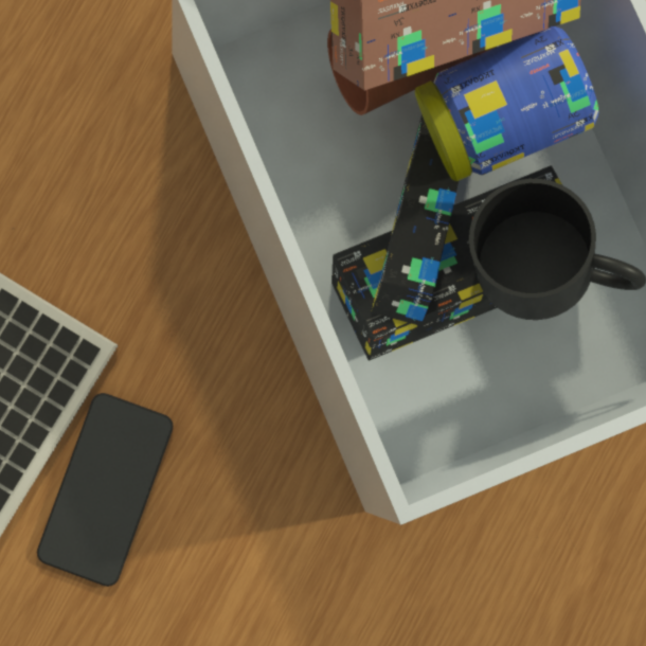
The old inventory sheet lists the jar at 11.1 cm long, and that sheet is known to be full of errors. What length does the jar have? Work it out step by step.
Depth ≈ 96.5 cm
Edges: (431, 136), (584, 70)
Span in pixels = √((584 − 431)² + (136 − 70)²) = 167 px
Focal length ≈ 1390 px
Actual span = depth × span in pixels / focal length = 96.5 × 167 / 1390 = 11.6 cm
